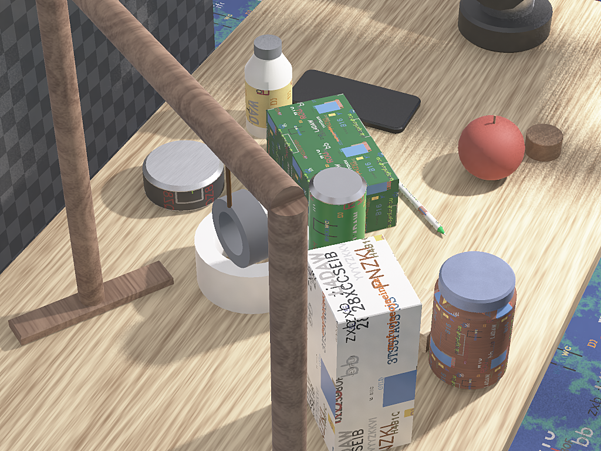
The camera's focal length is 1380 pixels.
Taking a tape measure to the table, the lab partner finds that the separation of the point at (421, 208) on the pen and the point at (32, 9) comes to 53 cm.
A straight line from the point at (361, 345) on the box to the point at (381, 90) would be 54.7 cm long.
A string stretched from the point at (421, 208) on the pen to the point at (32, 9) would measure 53 cm.
